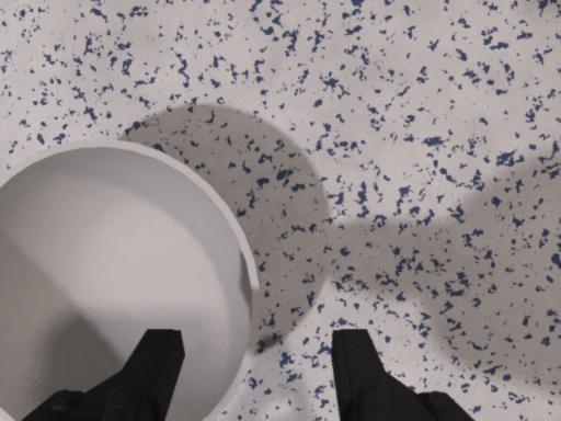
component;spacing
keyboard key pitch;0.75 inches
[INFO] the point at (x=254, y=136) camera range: 7 inches.
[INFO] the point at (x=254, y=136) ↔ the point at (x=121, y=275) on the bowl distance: 4 inches.
